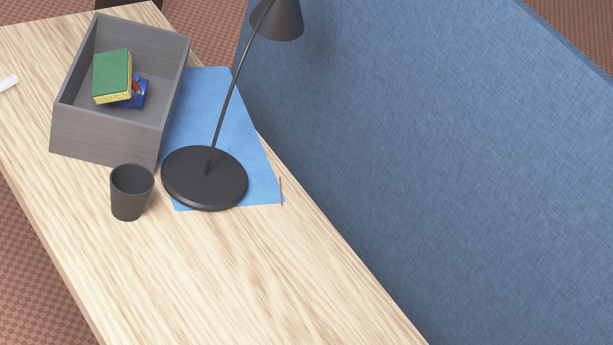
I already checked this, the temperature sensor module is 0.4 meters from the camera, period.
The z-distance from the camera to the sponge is 1.9 meters.
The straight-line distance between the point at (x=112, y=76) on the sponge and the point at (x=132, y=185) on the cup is 0.2 meters.
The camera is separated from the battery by 1.9 meters.
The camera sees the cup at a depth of 1.8 meters.
